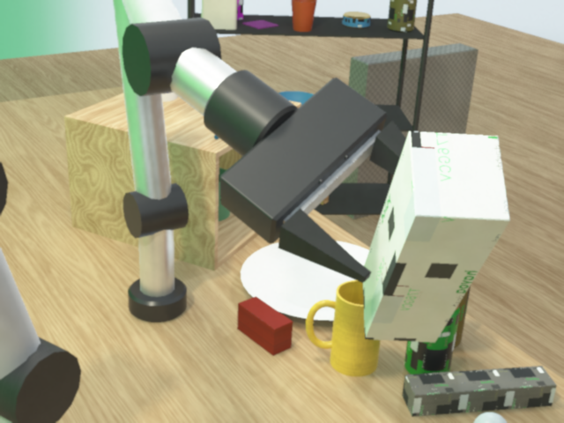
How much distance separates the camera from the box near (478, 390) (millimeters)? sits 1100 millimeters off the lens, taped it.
1100 millimetres
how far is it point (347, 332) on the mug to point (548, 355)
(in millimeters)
About 1753 millimetres
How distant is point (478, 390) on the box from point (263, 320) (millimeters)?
About 324 millimetres
